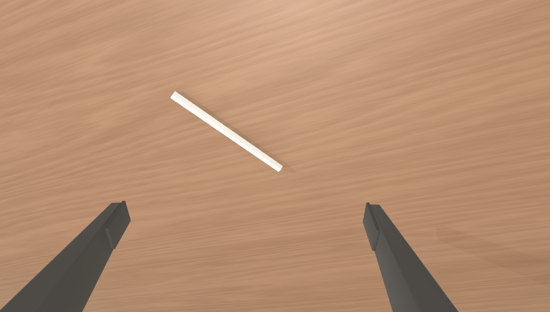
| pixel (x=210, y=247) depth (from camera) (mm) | 233 |
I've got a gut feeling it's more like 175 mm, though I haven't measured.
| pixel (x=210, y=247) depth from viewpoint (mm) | 233 |
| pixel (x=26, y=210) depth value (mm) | 225 |
